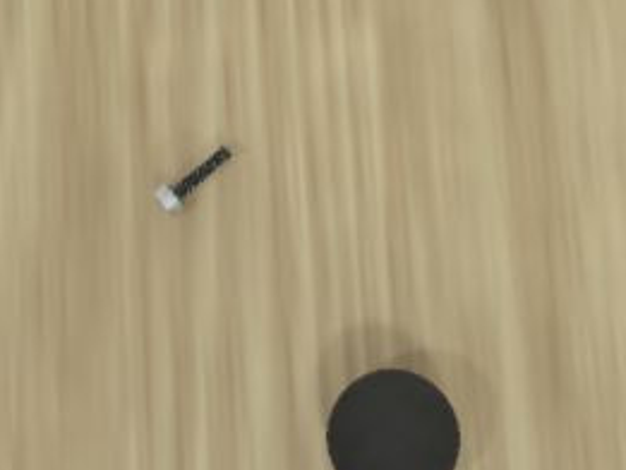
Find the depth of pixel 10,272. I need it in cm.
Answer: 34.7 centimeters.
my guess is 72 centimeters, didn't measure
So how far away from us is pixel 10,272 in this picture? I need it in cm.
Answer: 34.7 centimeters.
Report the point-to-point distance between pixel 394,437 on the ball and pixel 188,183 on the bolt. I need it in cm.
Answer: 10.5 centimeters.
